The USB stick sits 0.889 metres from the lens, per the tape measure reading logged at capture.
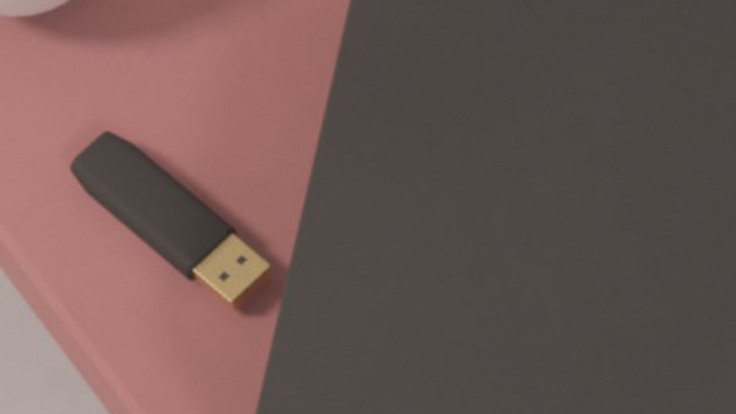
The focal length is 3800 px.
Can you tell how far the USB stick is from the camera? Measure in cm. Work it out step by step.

Distance from the camera = 88.9 cm (given)
Answer: 88.9 cm
